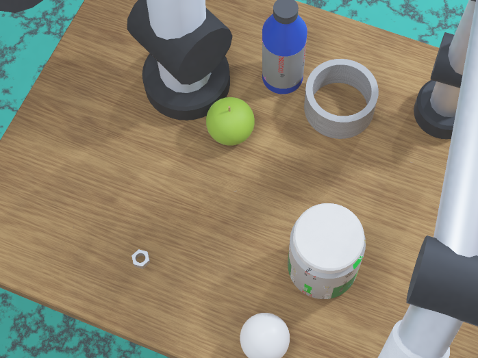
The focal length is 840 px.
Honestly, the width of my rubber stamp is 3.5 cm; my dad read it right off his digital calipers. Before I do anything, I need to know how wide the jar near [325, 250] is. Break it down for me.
Depth ≈ 92.5 cm
Opposite edges: (290, 239), (360, 262)
Apparent span = sqrt((360 - 290)^2 + (262 - 239)^2) = 74 px
True span = depth * apparent span / focal length = 92.5 * 74 / 840 = 8.1 cm
